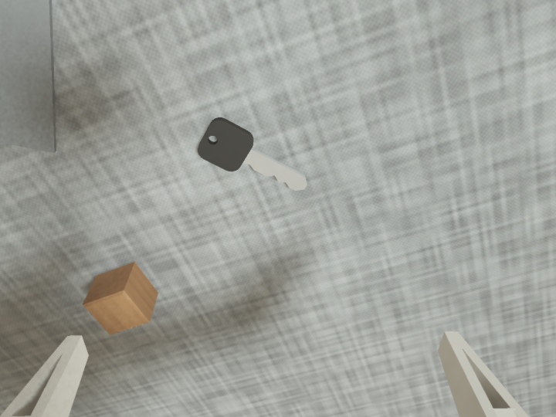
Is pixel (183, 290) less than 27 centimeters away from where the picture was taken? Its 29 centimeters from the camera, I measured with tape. no
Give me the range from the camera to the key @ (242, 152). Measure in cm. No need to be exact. 23
